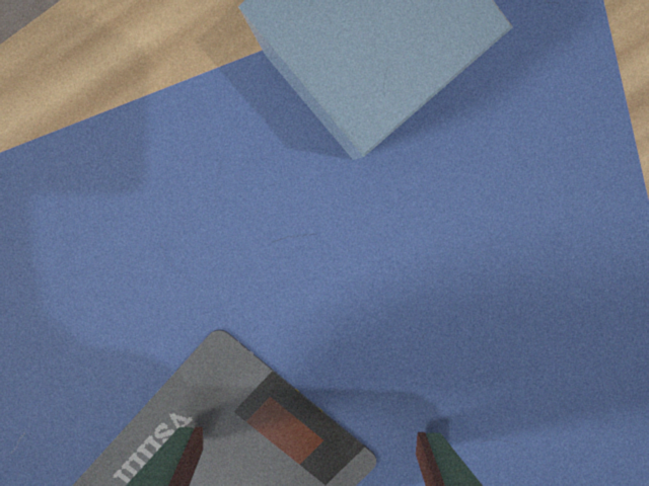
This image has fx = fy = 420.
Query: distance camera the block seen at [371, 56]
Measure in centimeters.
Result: I'd say 6.3 cm.
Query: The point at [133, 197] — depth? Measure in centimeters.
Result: Depth: 9.6 cm.
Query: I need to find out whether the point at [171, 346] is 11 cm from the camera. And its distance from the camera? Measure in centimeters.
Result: Looks like 10.2 cm.
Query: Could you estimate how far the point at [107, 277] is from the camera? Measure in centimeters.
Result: Around 9.9 cm.
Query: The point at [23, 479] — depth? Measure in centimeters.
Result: 10.9 cm.
